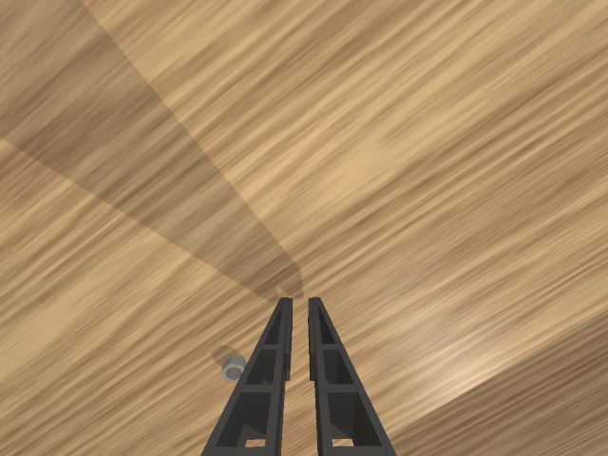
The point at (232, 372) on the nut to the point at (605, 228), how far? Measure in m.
0.176 m.
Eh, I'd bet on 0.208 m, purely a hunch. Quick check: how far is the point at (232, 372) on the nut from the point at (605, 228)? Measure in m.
0.176 m.
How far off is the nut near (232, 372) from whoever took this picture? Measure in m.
0.113 m.
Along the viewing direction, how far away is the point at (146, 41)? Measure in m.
0.077 m.
